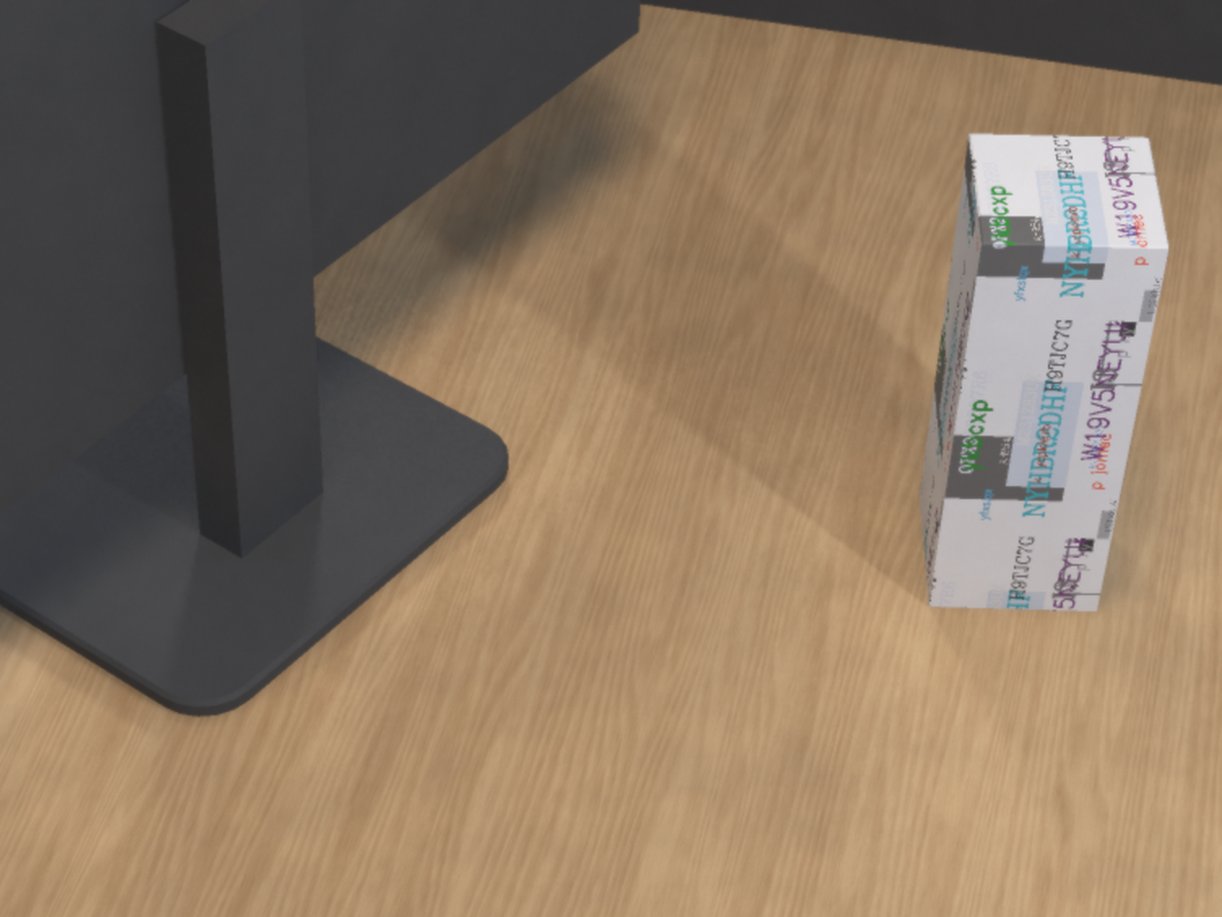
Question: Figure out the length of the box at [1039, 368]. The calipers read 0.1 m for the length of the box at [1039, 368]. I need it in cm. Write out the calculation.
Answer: True span ≈ 10.0 cm (as stated)
There's nothing to calculate: the length is 10.0 cm.
